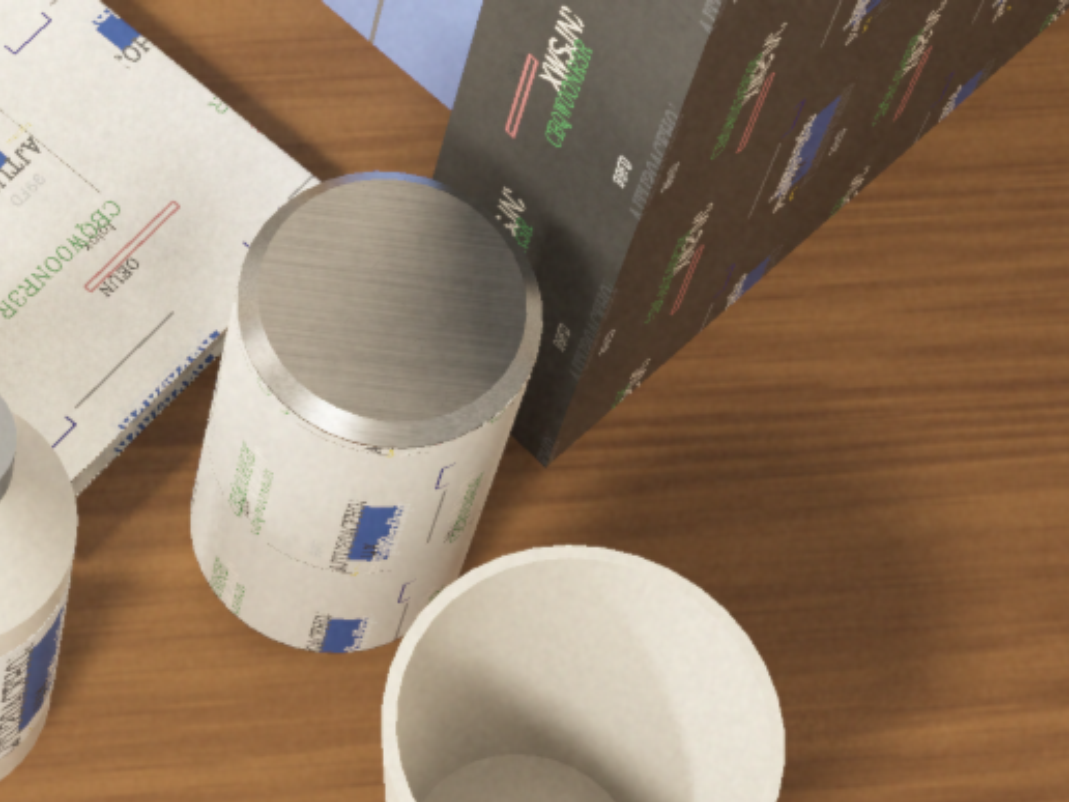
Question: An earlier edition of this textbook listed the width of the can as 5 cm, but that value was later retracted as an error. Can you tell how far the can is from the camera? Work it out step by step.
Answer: Physical size ≈ 6.4 cm
Endpoints: (220, 363), (498, 461)
Size in the image = √((498 - 220)² + (461 - 363)²) = 295 px
Focal length ≈ 4580 px
Depth = focal length · physical size / size in the image = 4580 · 6.4 / 295 = 99.4 cm
